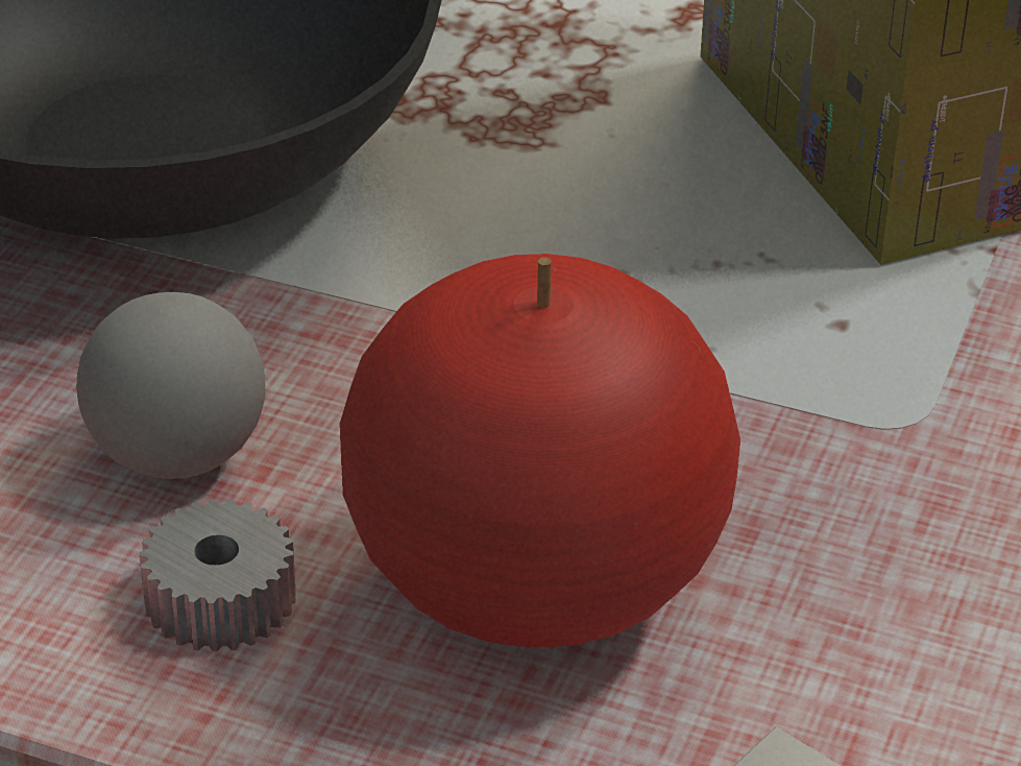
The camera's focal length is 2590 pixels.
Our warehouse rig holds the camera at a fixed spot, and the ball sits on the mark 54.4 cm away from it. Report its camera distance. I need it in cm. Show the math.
Distance = 54.4 cm (given)
There's nothing to calculate: the depth is 54.4 cm.
